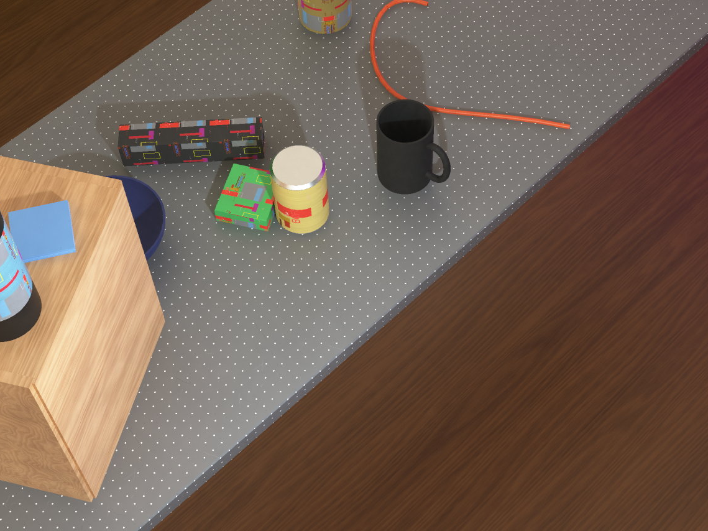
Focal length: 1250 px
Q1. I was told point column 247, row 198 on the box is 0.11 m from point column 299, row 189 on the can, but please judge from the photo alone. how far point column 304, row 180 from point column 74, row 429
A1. About 0.45 m

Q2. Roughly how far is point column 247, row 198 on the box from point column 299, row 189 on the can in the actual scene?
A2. About 0.12 m

